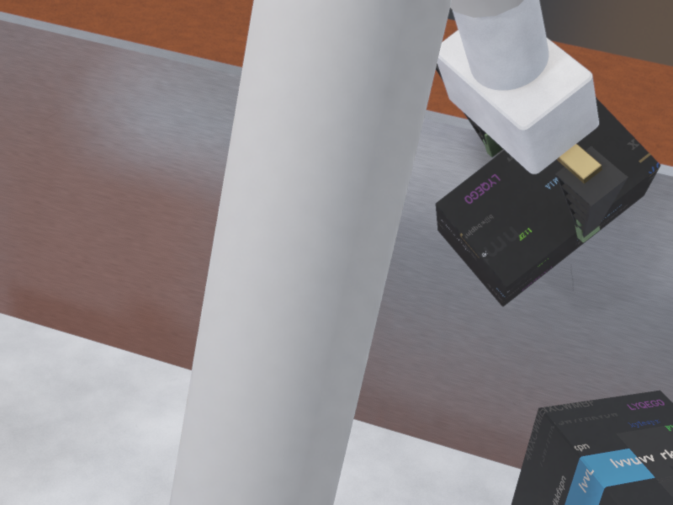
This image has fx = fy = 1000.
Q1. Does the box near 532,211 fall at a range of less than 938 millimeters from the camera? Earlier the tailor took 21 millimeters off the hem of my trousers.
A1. Yes

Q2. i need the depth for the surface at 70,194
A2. 947 millimeters

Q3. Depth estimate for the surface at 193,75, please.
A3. 853 millimeters

